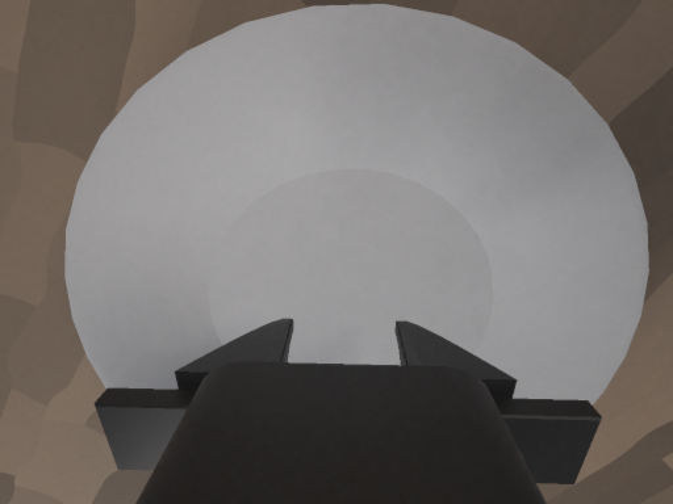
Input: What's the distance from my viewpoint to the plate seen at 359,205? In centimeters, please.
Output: 14.1
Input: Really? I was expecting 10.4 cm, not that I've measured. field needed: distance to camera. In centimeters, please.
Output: 14.1
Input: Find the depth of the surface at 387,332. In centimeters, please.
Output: 16.5
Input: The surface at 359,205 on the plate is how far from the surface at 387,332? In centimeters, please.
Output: 6.6
